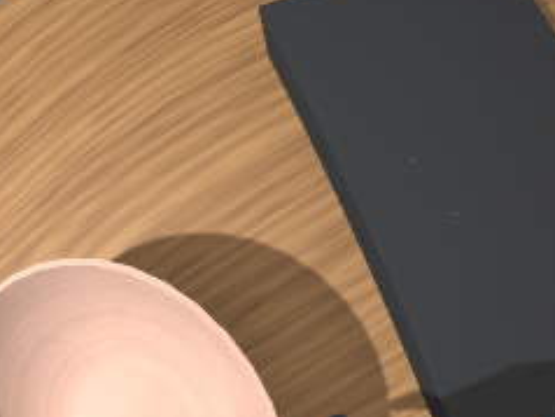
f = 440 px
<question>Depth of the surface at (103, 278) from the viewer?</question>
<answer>7.2 in</answer>
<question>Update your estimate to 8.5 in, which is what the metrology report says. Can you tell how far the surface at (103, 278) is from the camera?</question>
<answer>8.5 in</answer>
